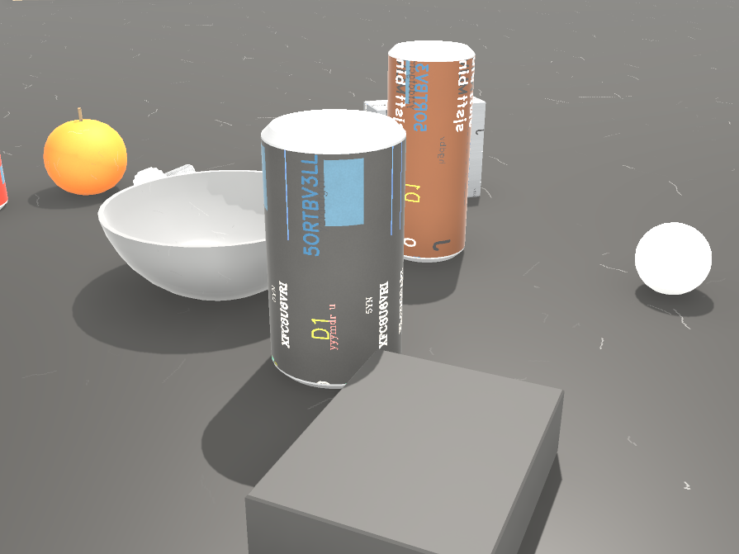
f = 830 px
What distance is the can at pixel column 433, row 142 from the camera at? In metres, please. 0.51 m
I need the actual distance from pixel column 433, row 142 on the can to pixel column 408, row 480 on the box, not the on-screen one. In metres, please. 0.27 m
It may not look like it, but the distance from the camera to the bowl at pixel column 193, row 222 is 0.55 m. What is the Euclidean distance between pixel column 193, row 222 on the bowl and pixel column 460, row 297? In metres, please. 0.19 m
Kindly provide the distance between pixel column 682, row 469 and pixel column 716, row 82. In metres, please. 0.89 m
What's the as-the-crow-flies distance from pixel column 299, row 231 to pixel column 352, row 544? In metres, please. 0.15 m
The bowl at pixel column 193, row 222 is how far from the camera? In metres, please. 0.55 m
